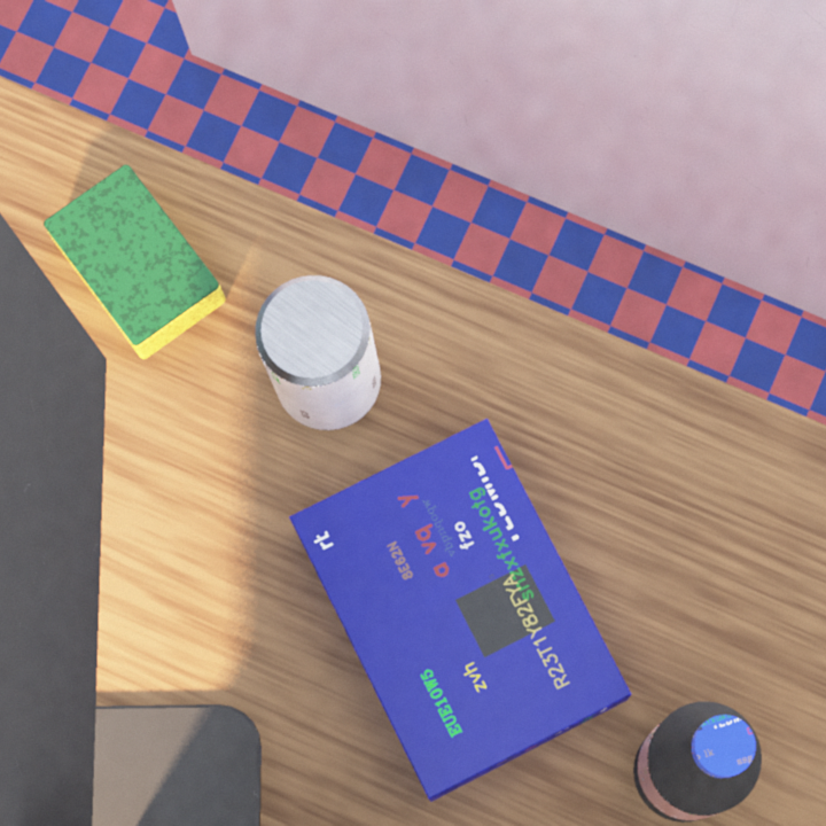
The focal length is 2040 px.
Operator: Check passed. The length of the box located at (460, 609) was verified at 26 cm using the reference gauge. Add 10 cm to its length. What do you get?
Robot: 36 cm
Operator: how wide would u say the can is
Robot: Roughly 8.7 cm
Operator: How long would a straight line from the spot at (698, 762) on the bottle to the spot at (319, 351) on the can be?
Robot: Roughly 45.1 cm
